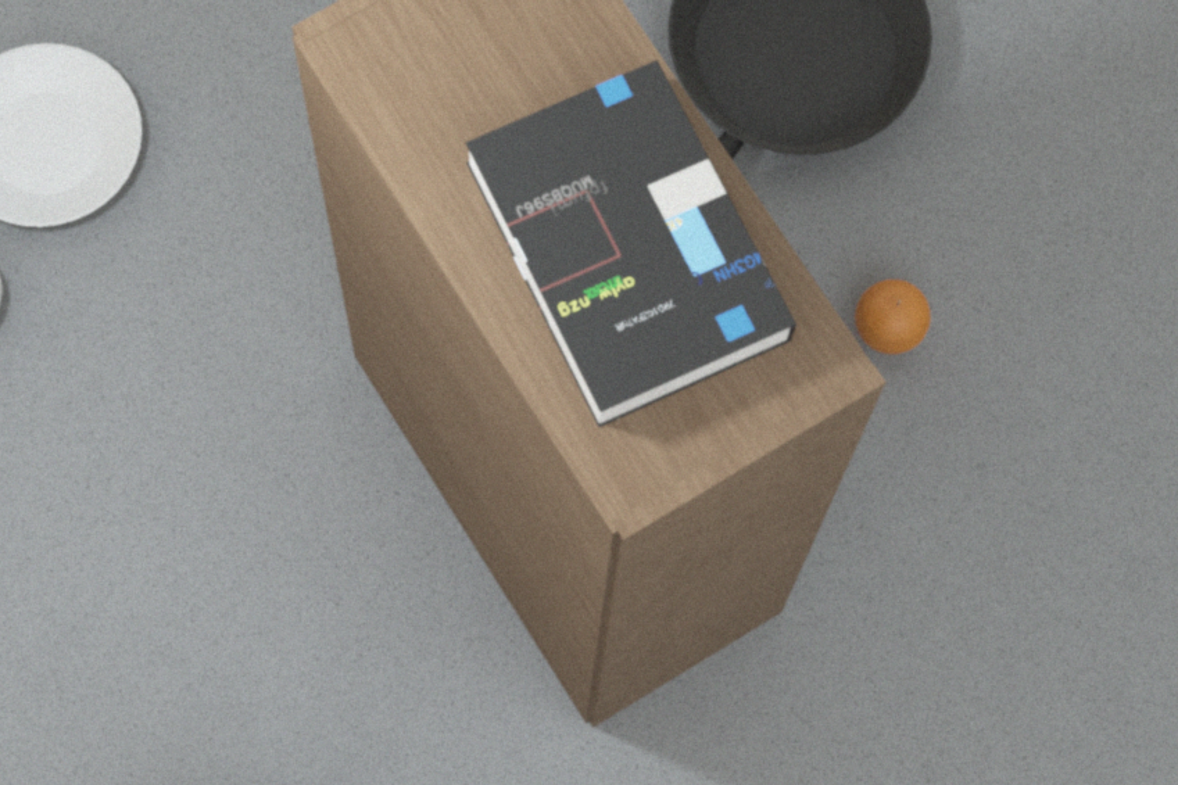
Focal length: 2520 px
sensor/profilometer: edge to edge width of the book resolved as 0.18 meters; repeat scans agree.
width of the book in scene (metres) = 0.18
